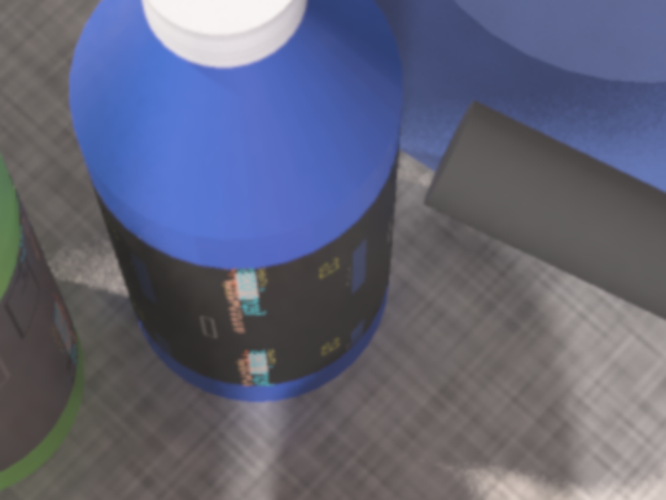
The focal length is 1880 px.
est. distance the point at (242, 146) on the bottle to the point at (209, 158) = 0.7 cm
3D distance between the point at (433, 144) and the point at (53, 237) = 10.3 cm
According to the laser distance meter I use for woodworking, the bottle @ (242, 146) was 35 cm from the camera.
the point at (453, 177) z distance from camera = 34.2 cm
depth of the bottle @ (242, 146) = 35 cm
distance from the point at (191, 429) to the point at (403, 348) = 5.7 cm
